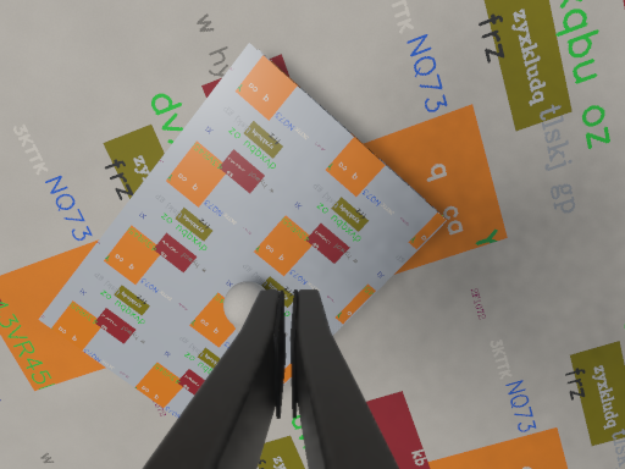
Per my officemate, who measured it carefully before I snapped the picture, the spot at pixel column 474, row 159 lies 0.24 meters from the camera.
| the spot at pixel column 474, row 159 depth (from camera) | 0.24 meters |
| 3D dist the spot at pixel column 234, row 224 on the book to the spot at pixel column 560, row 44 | 0.18 meters |
